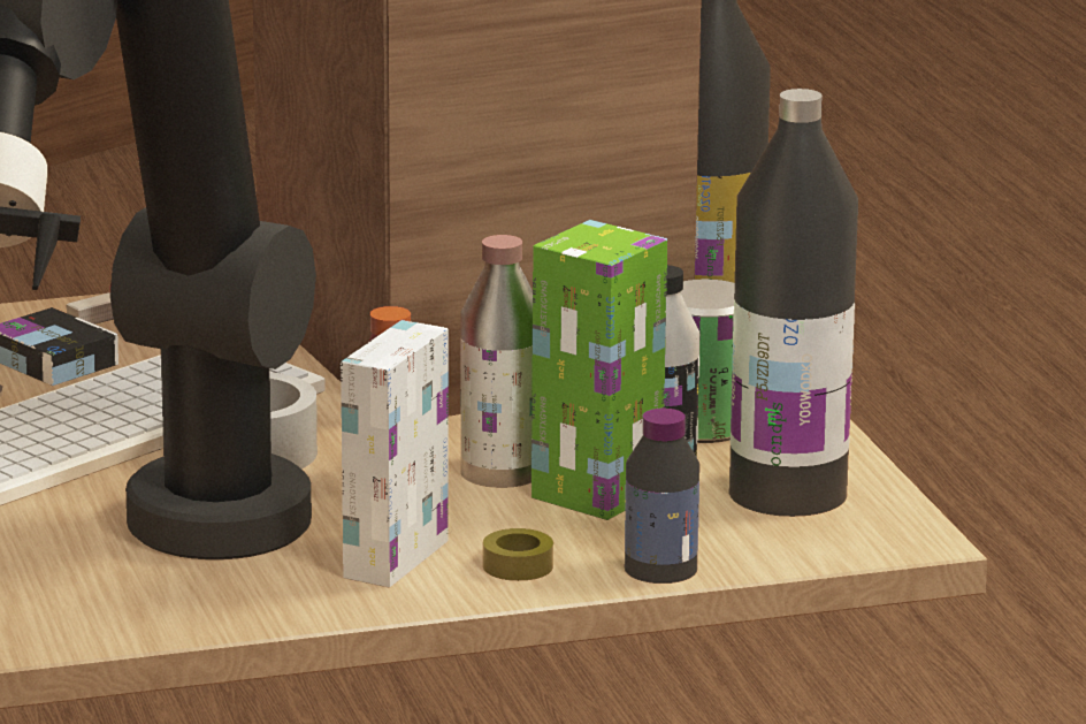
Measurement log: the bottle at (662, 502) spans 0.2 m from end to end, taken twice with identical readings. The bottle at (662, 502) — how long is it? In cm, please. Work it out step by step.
Real span ≈ 20.0 cm, as given
Answer: 20.0 cm
